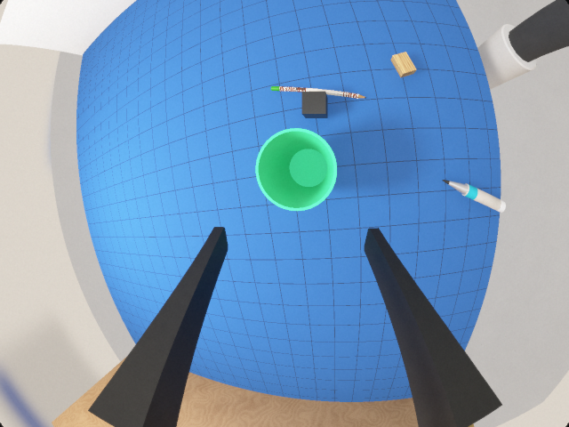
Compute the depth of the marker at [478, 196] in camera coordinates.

22.1 cm

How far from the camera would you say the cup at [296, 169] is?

29.9 cm

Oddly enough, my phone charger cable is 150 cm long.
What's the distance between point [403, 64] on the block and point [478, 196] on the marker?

20.7 cm

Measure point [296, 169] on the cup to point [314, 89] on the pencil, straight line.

11.6 cm

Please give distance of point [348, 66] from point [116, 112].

50.5 cm

